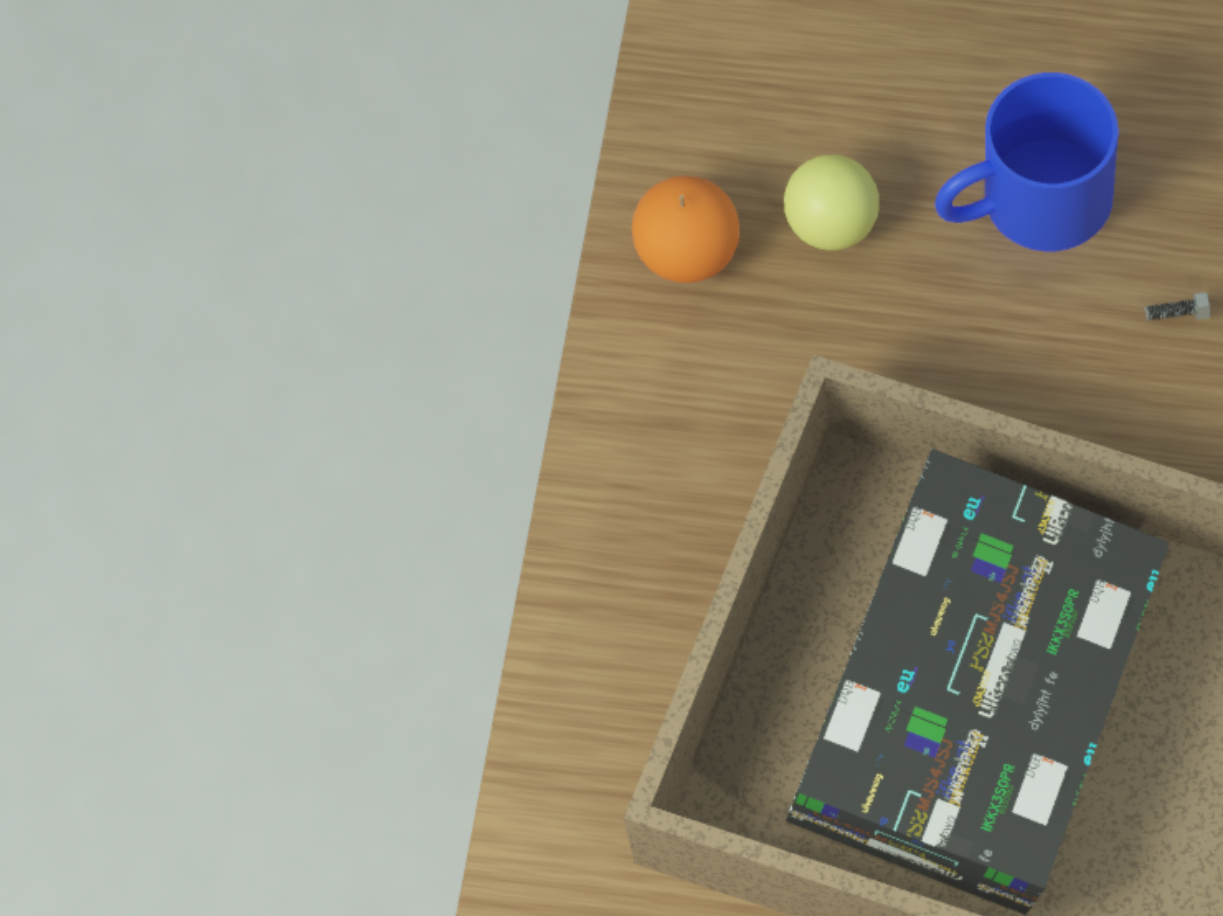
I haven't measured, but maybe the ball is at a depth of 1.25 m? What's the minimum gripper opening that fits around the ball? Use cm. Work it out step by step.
Distance from the camera ≈ 231.8 cm
Edges: (798, 169), (864, 235)
Size in pixels = sqrt((864 - 798)^2 + (235 - 169)^2) = 93 px
Focal length ≈ 3910 px
Real size = distance from the camera * size in pixels / focal length = 231.8 * 93 / 3910 = 5.5 cm
